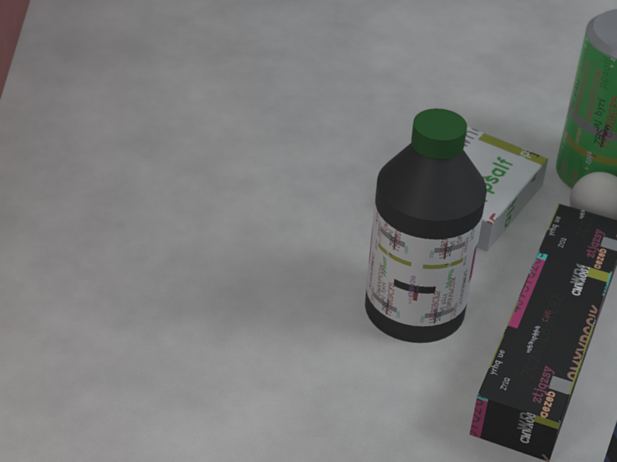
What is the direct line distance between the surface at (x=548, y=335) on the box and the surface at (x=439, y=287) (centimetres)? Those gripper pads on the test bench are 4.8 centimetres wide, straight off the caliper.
6.8 cm
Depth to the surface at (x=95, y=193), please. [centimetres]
83.2 cm
